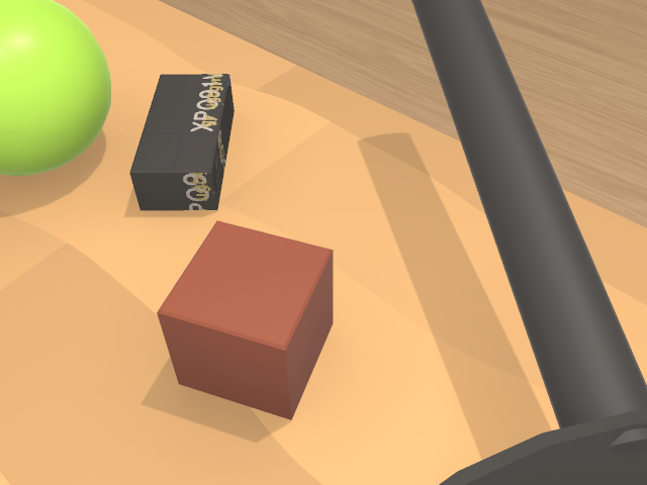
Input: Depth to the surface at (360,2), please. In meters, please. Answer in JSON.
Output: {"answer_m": 2.097}
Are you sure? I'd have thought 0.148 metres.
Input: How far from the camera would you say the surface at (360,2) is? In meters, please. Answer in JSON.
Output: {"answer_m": 2.097}
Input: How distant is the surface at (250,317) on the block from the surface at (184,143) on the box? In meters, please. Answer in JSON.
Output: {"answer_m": 0.101}
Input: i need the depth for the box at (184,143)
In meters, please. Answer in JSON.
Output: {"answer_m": 0.255}
